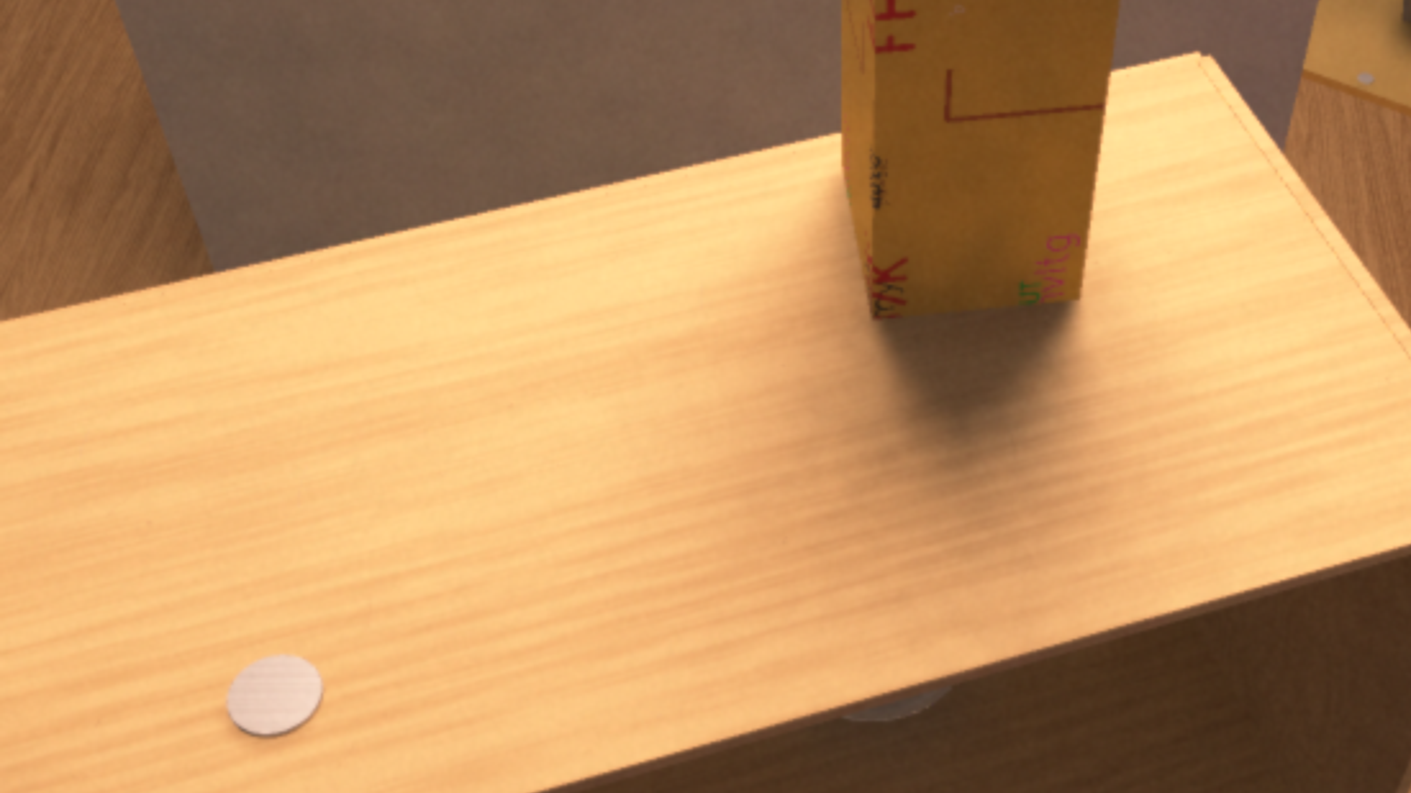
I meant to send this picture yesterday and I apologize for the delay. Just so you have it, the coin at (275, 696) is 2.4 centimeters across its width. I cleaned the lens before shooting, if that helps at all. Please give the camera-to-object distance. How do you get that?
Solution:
Actual size: about 2.4 cm (from the question)
Endpoints: (241, 729), (308, 662)
Size in the image = sqrt((308 - 241)^2 + (729 - 662)^2) = 95 px
Focal length: about 1870 px
Distance = focal length * actual size / size in the image = 1870 * 2.4 / 95 = 47.2 cm
